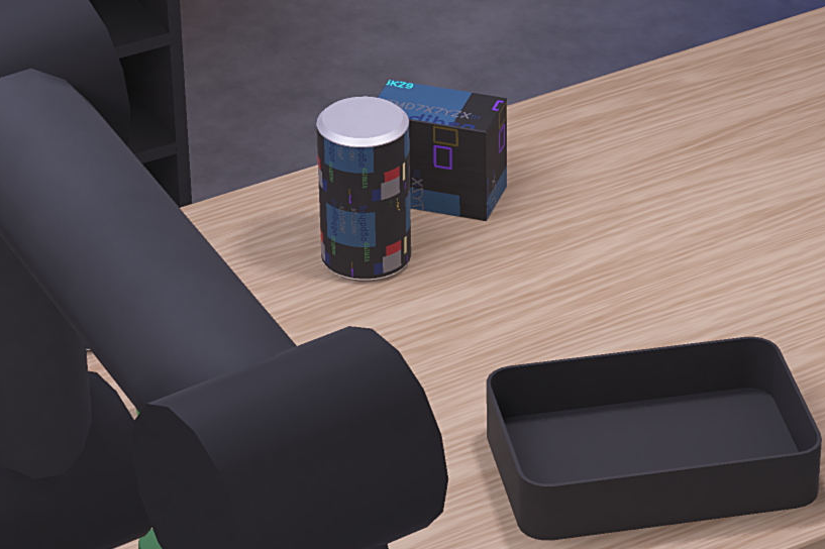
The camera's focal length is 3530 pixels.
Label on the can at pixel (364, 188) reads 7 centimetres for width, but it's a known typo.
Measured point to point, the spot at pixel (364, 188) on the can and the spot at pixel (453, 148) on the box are 11 centimetres apart.
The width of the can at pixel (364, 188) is 6 centimetres.
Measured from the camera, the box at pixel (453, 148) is 261 centimetres away.
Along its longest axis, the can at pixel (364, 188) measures 13 centimetres.
